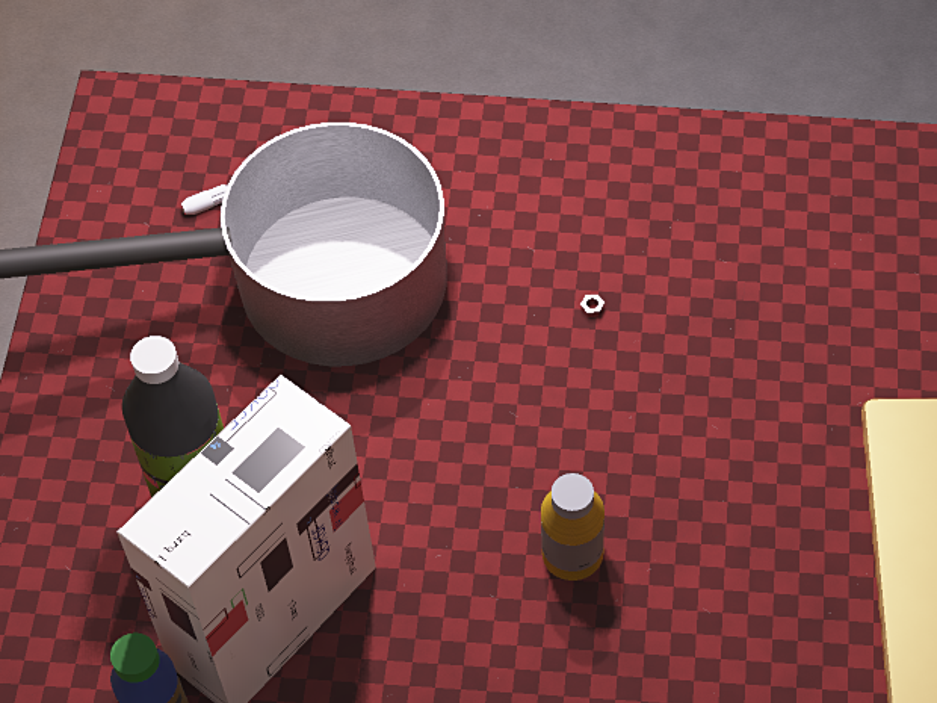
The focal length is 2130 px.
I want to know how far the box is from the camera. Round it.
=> About 1.4 meters
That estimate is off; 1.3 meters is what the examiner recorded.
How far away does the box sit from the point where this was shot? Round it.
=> 1.3 meters
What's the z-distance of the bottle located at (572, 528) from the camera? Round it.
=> About 1.4 meters
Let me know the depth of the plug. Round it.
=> About 1.6 meters
